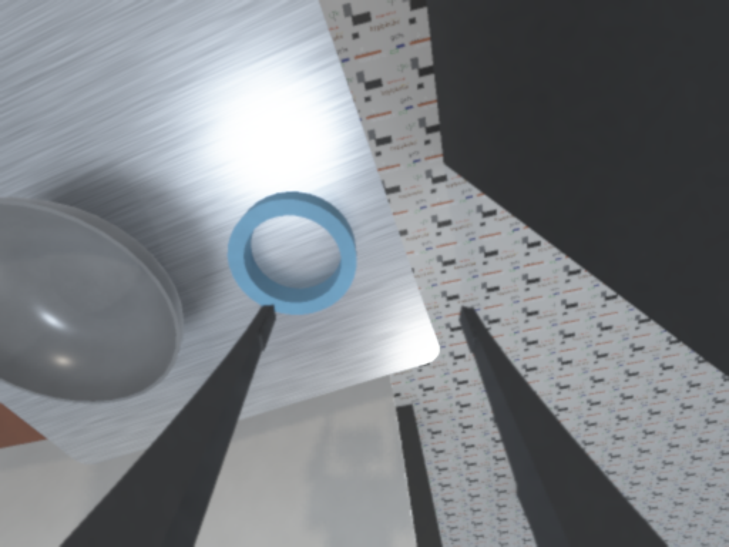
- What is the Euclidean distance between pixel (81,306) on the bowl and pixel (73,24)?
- around 216 mm
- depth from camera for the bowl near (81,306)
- around 302 mm
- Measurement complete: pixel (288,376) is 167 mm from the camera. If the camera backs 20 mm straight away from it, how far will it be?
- 187 mm
